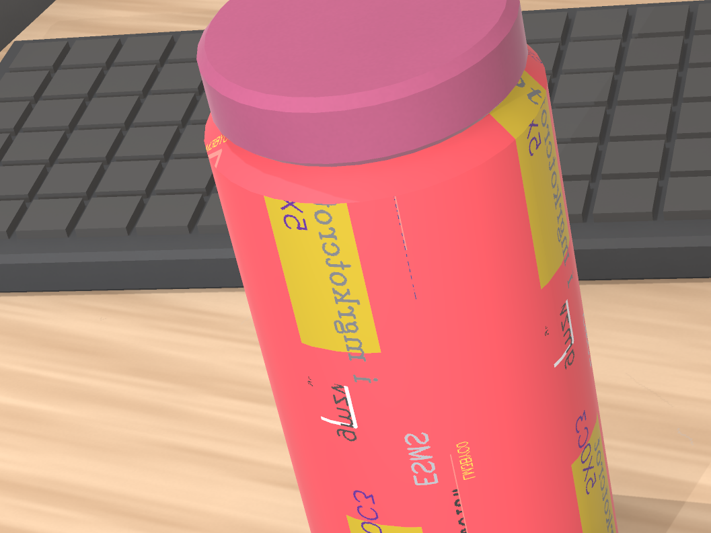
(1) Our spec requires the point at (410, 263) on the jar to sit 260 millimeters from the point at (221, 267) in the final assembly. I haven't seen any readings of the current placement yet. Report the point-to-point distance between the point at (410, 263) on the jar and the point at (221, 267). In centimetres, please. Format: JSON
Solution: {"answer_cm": 20.8}
